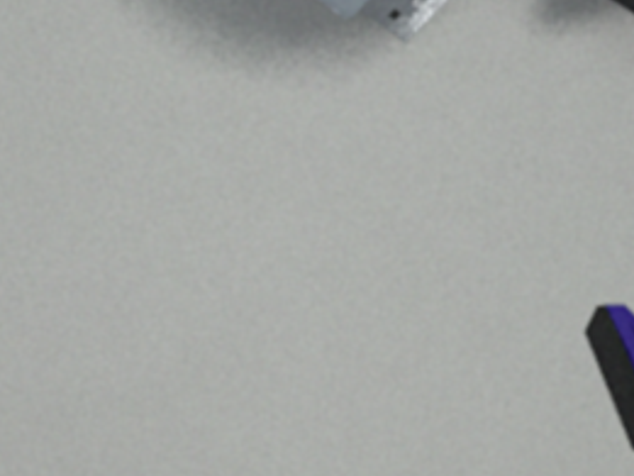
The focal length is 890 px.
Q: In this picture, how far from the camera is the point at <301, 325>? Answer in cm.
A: 23 centimetres
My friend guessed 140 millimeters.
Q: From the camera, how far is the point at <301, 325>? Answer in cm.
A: 23 centimetres
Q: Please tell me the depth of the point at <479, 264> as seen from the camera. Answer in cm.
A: 21.4 centimetres
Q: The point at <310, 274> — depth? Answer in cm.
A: 21.8 centimetres
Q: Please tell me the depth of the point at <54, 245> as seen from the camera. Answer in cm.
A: 21.6 centimetres
